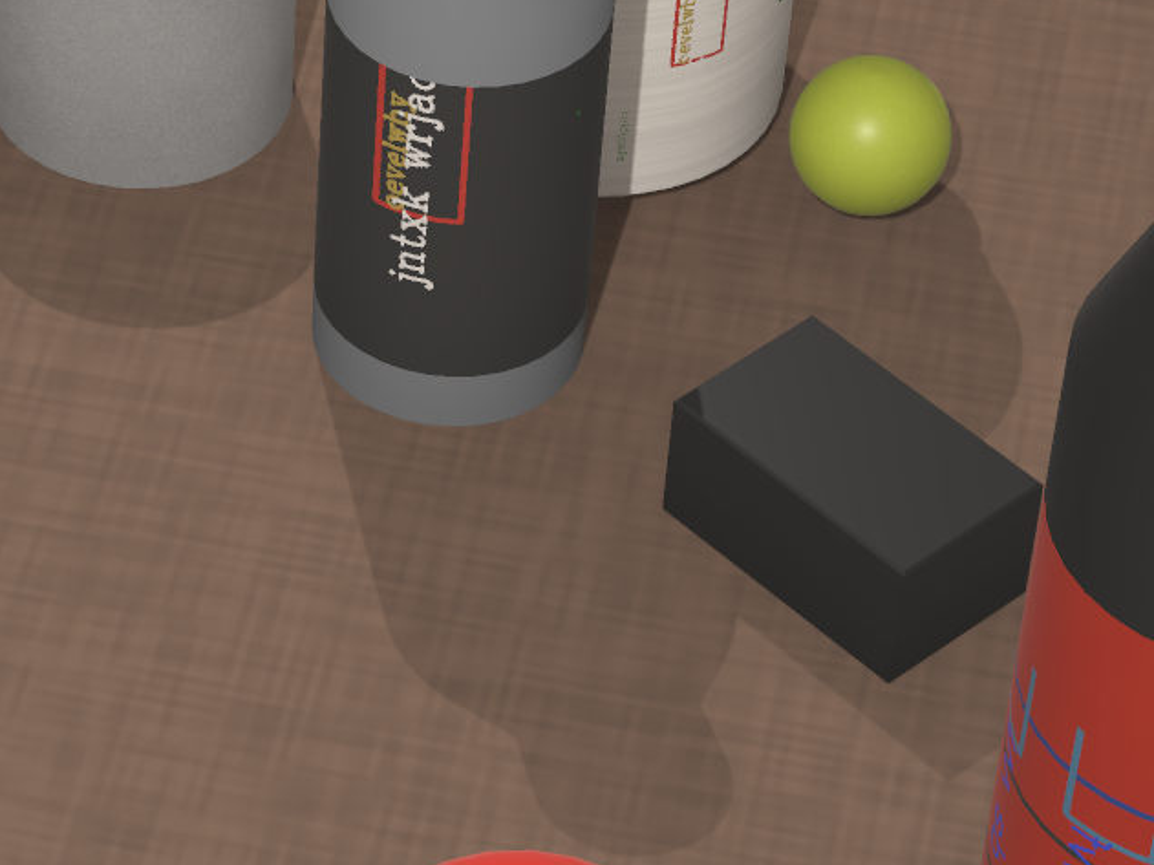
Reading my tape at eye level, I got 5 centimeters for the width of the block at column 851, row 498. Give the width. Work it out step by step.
Actual size = 5.0 cm (as stated)
Answer: 5.0 cm
